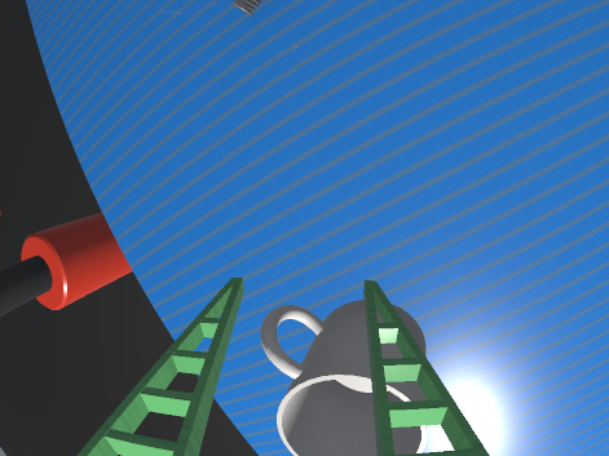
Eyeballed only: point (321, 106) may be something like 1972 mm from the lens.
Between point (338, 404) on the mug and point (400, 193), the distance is 166 mm.
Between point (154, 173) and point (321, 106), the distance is 152 mm.
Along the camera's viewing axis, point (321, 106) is 254 mm out.
